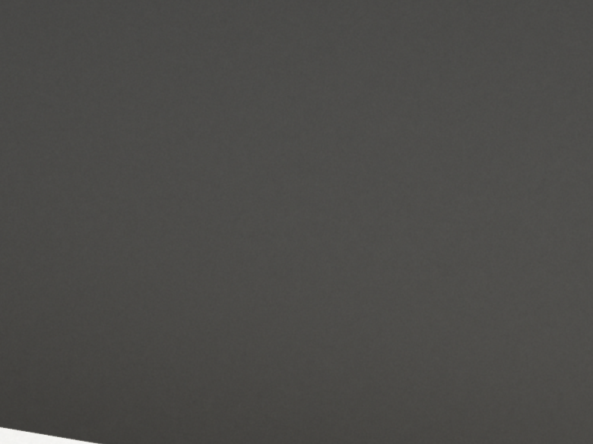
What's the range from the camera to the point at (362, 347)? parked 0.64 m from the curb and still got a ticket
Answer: around 0.201 m
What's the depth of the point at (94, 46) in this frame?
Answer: around 0.187 m
